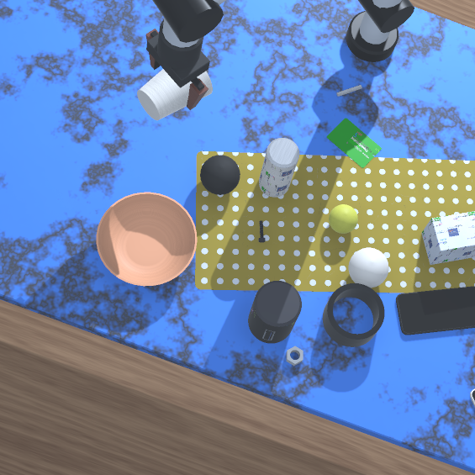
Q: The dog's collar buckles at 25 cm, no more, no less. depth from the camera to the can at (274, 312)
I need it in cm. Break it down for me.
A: True size ≈ 7.1 cm
Opposite edges: (254, 301), (295, 322)
Size in the image = √((295 - 254)² + (322 - 301)²) = 46 px
Focal length ≈ 1120 px
Distance from the camera = focal length × true size / size in the image = 1120 × 7.1 / 46 = 172.9 cm
